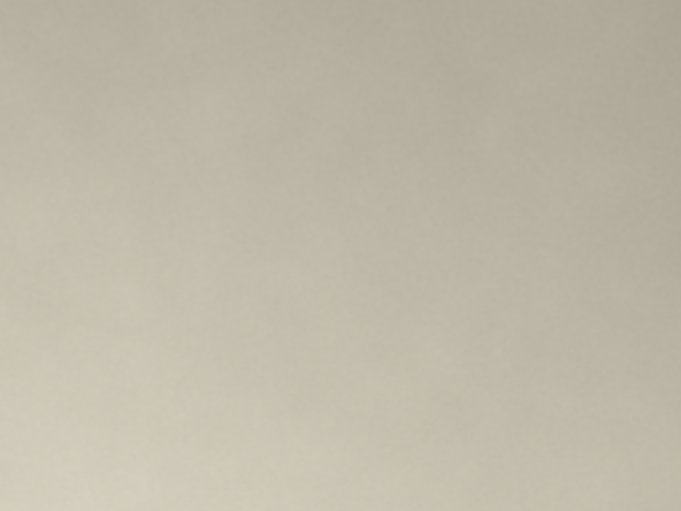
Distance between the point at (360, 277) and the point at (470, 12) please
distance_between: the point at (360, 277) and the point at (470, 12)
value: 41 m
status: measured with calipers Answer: Roughly 41 mm. The 41 m figure must have the wrong number or unit.
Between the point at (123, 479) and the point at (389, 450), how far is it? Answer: 42 mm.
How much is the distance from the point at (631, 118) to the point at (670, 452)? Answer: 56 mm.
